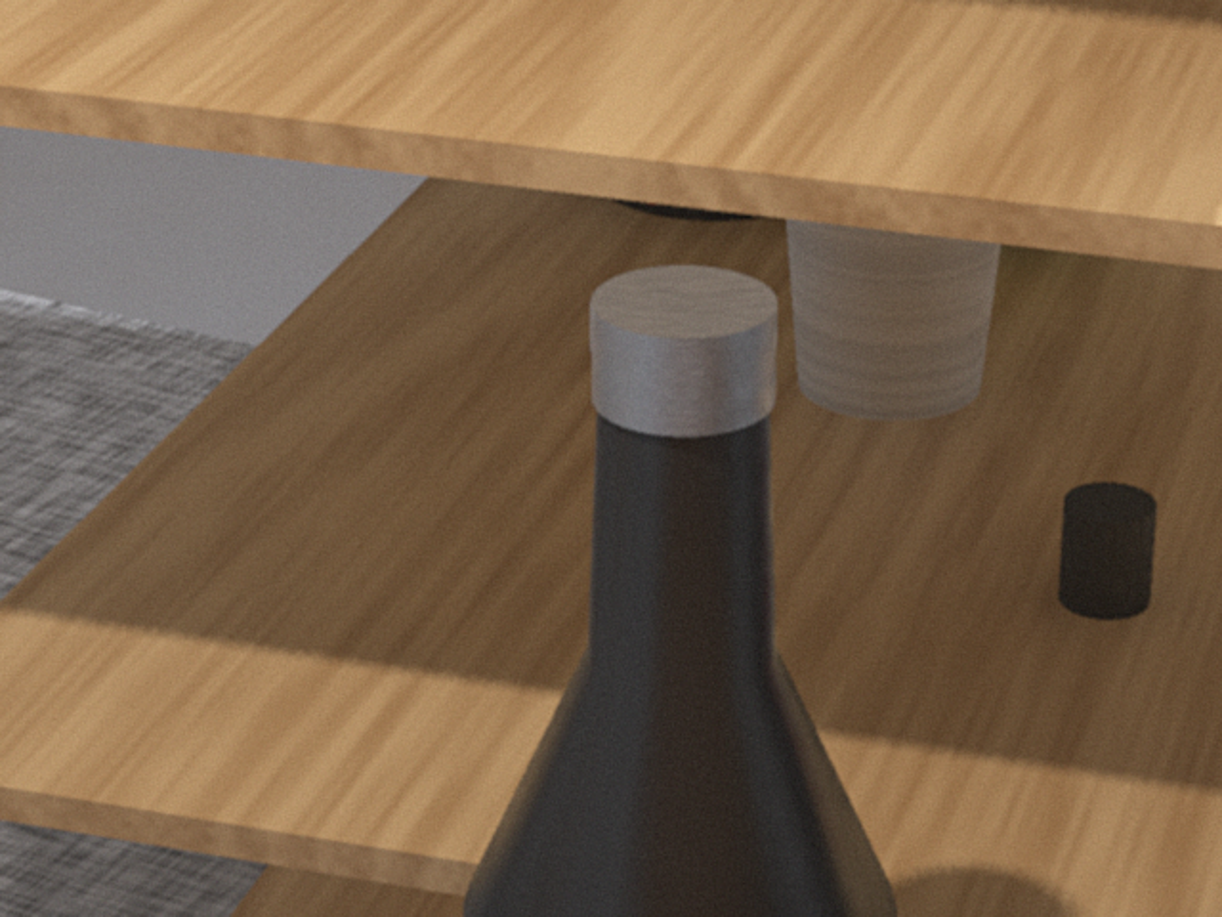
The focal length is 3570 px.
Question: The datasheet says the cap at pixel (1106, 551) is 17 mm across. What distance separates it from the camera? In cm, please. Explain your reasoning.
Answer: Actual size ≈ 1.7 cm (as stated)
Edge pixels: (1060, 548), (1152, 553)
Size in the image = √((1152 - 1060)² + (553 - 548)²) = 92 px
Distance = focal length · actual size / size in the image = 3570 · 1.7 / 92 = 66.0 cm
